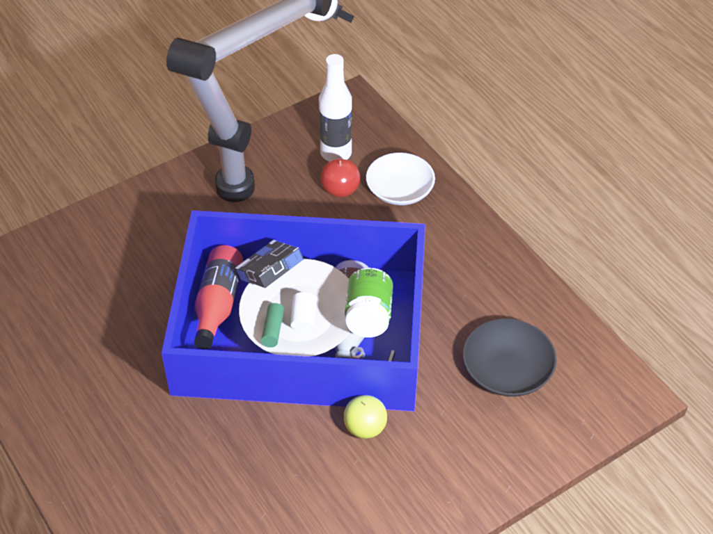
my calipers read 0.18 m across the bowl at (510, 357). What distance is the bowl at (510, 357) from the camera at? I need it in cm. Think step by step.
Physical size = 18.0 cm, as given
Edge pixels: (464, 357), (555, 357)
Size in pixels = 555 - 464 = 91 px
Focal length ≈ 1250 px
Depth = focal length × physical size / size in pixels = 1250 × 18.0 / 91 = 247.3 cm
